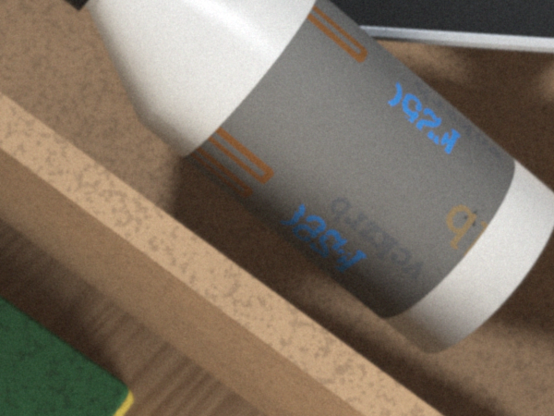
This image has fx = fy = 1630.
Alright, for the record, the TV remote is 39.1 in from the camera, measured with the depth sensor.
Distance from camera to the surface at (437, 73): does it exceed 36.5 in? no
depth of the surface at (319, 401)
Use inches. ~15.9 in
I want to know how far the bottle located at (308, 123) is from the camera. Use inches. ~15.2 in
